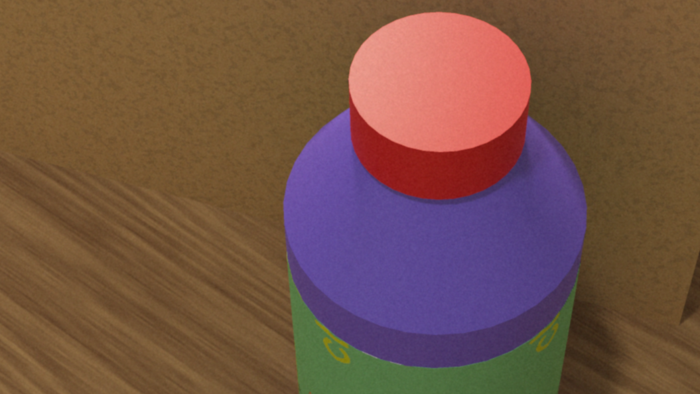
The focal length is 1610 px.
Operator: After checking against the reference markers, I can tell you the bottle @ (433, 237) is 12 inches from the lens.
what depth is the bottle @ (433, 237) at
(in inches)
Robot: 12 inches
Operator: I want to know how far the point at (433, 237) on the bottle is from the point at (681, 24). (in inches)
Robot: 2.9 inches
